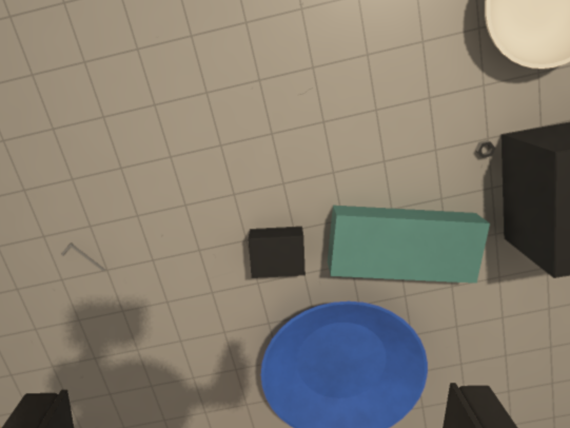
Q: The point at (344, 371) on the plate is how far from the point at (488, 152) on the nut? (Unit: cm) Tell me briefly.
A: Close to 25 centimeters.
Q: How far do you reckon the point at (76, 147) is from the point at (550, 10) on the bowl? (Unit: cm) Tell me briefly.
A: Roughly 39.9 centimeters.
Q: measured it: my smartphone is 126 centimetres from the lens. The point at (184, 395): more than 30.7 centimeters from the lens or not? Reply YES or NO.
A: YES
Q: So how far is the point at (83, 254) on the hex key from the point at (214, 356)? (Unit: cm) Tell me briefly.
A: Looks like 16.1 centimeters.
